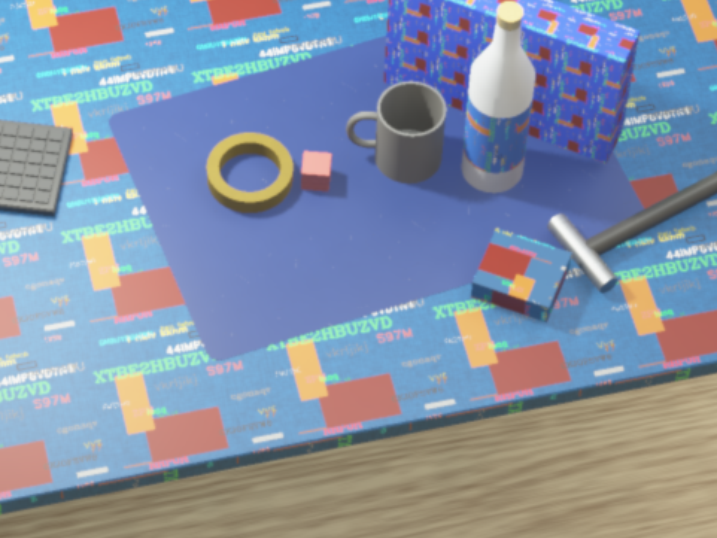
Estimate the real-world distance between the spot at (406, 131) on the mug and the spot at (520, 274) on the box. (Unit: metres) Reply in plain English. The spot at (406, 131) on the mug and the spot at (520, 274) on the box are 0.27 m apart.
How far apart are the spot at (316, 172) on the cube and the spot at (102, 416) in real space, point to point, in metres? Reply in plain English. Taking depth into account, the spot at (316, 172) on the cube and the spot at (102, 416) are 0.41 m apart.
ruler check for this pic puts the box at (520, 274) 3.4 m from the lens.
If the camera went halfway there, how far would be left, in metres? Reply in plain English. It works out to 1.7 m.
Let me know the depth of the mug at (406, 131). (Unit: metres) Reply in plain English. Along the camera's viewing axis, the mug at (406, 131) is 3.55 m out.
